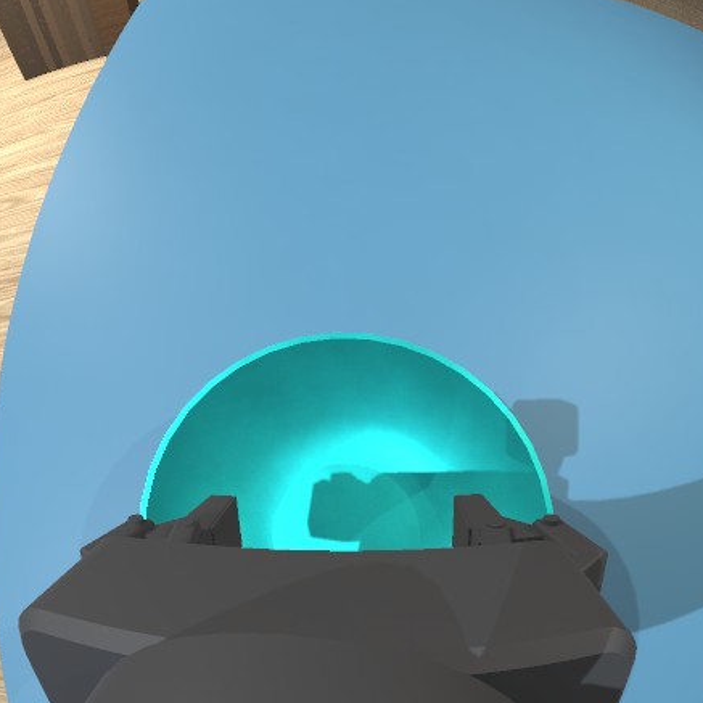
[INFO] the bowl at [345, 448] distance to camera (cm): 23
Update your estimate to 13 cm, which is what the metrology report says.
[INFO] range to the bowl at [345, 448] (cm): 13
